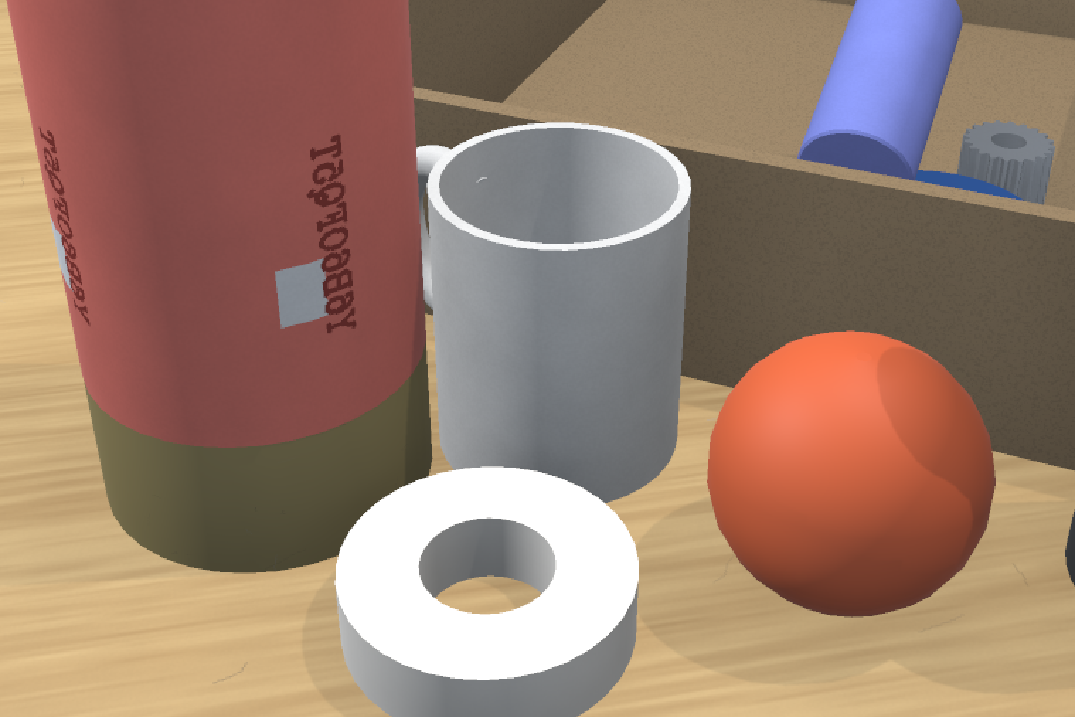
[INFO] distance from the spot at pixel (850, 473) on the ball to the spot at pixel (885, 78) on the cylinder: 18.3 centimetres
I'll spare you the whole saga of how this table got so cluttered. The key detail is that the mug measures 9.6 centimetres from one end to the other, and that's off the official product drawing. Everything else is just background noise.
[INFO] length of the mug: 9.6 centimetres
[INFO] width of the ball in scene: 6.4 centimetres
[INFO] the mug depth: 36.8 centimetres
